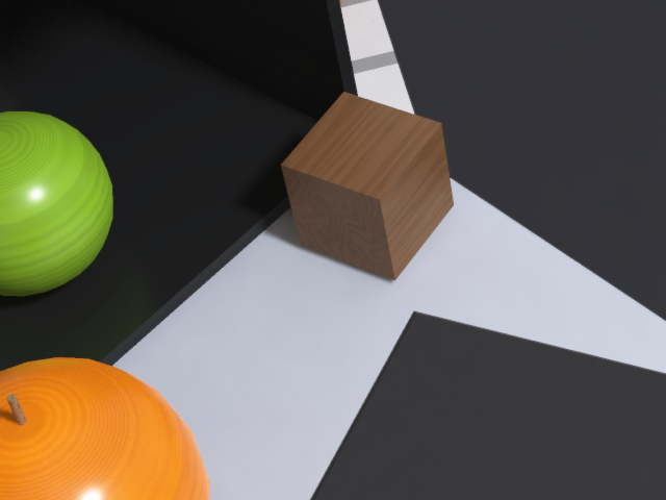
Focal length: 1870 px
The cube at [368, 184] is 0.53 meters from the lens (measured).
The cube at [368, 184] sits 0.53 meters from the camera.
